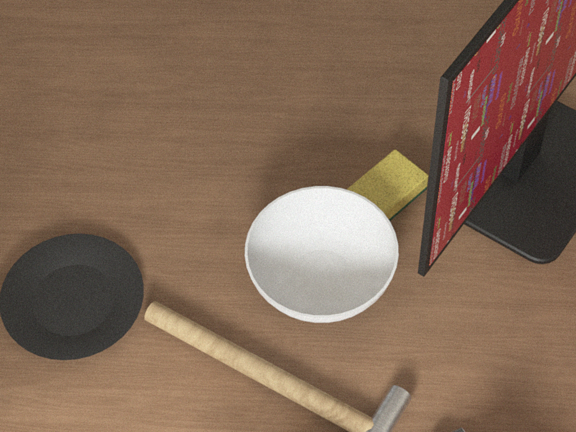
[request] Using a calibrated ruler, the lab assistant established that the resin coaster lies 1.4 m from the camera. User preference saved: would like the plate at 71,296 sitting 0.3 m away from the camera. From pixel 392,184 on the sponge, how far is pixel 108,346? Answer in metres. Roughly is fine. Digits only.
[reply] 0.4
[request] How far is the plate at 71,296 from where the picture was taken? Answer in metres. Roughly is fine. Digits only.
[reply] 1.5
